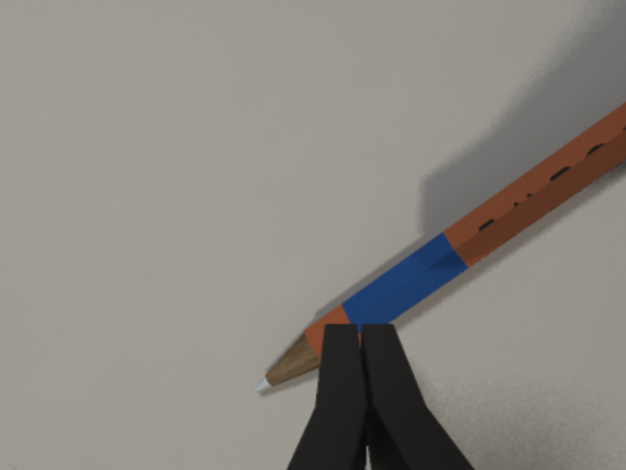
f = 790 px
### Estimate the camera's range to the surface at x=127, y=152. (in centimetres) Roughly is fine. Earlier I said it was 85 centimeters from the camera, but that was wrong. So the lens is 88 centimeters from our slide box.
15 centimeters.

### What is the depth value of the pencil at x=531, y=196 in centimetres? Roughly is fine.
15 centimeters.

